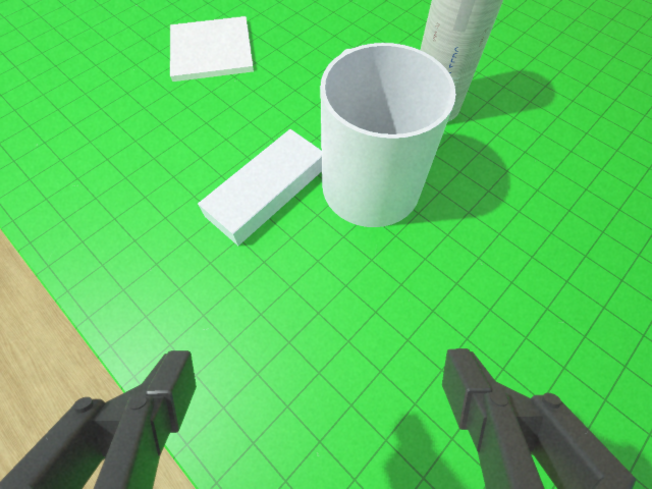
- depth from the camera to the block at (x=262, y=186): 33.3 cm
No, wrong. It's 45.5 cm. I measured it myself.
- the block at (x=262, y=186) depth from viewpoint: 45.5 cm
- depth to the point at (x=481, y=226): 46.5 cm
